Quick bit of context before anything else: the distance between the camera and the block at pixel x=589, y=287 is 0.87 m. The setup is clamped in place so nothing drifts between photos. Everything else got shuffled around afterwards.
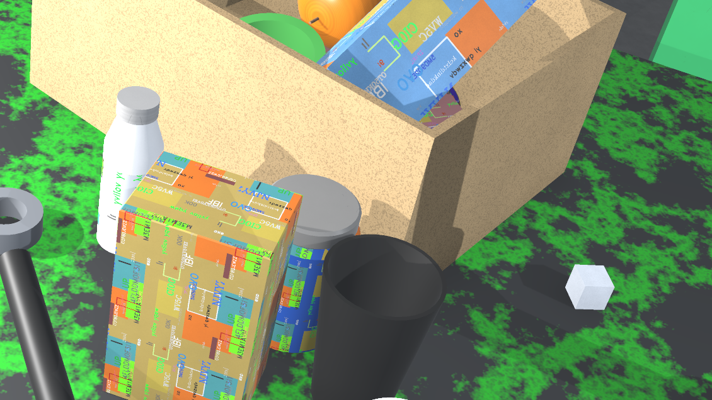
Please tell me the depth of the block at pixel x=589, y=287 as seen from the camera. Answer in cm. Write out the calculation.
Distance from the camera = 87.0 cm (as stated)
So the depth is 87.0 cm.
